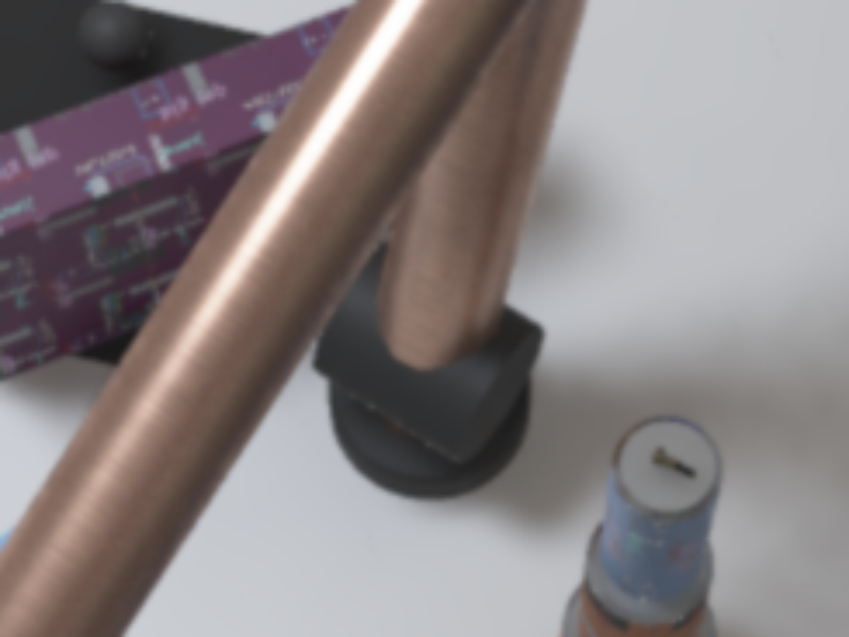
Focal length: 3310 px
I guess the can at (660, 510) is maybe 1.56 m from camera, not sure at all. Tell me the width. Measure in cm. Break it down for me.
Distance from the camera ≈ 156.6 cm
Opposite edges: (607, 498), (713, 519)
Size in pixels = √((713 − 607)² + (519 − 498)²) = 108 px
True size = distance from the camera × size in pixels ÷ focal length = 156.6 × 108 ÷ 3310 = 5.1 cm
